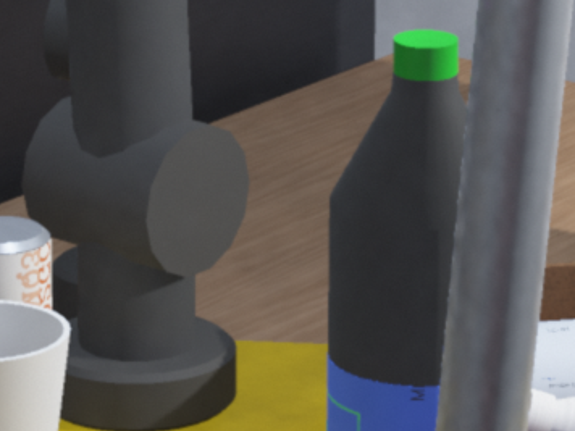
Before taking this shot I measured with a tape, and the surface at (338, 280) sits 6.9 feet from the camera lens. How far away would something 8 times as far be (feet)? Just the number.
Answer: 55.2
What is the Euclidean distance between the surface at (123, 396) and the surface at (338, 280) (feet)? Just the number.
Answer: 1.3
